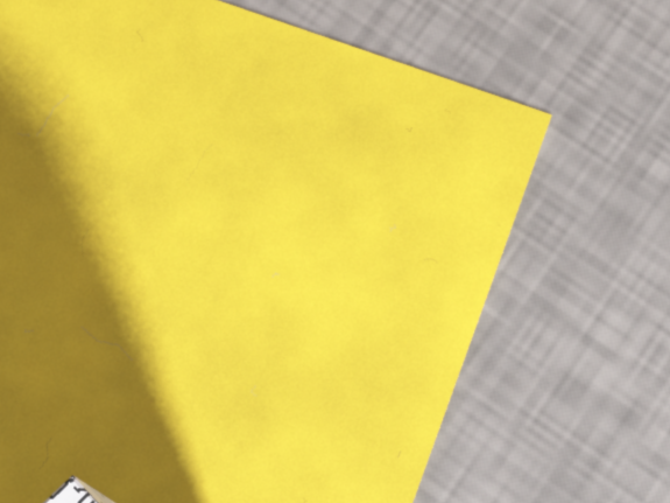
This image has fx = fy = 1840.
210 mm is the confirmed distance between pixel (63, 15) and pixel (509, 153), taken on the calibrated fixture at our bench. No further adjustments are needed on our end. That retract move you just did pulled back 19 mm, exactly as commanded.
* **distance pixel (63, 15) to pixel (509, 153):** 210 mm
